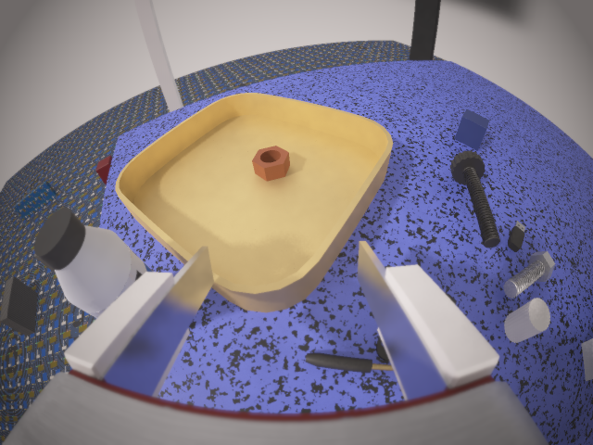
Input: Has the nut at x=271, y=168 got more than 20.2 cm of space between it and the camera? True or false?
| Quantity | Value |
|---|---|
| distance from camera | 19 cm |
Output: false
